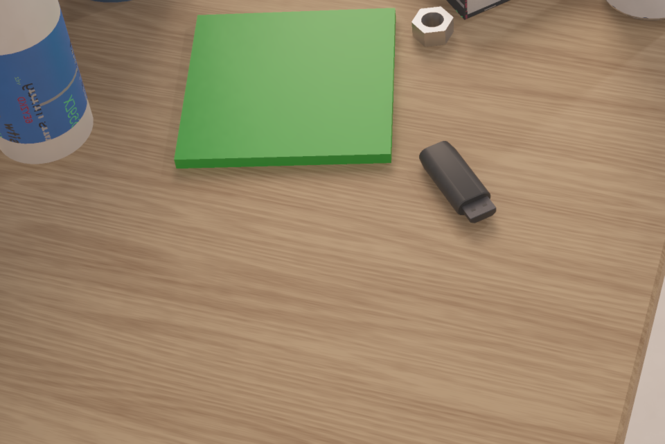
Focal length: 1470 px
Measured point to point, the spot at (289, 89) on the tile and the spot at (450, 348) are 180 mm apart.
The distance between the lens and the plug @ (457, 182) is 700 mm.
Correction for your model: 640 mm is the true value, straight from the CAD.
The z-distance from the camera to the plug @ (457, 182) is 640 mm.
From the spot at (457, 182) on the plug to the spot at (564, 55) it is 102 mm.
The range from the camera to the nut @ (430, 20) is 718 mm.
